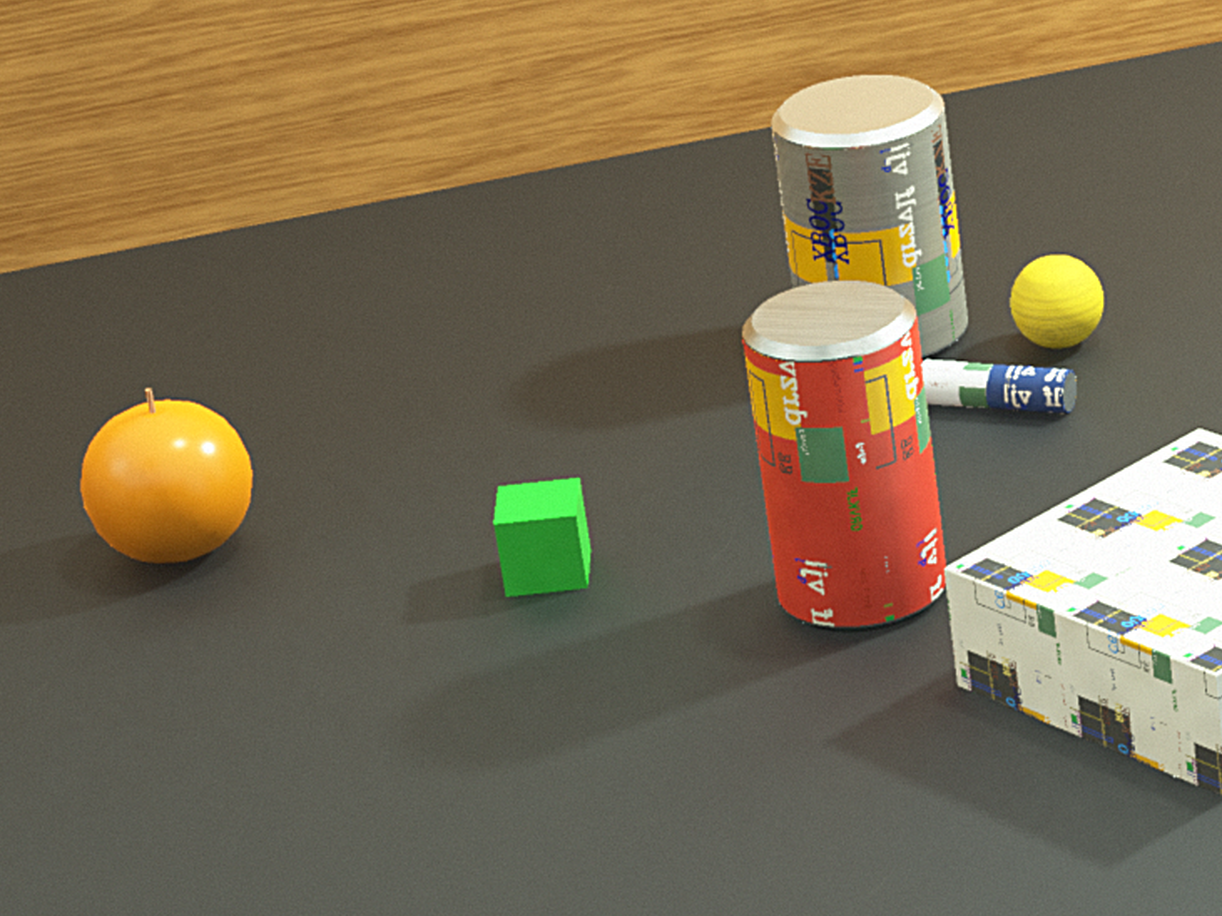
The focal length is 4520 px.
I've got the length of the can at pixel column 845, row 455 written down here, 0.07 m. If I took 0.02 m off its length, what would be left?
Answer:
0.05 m.
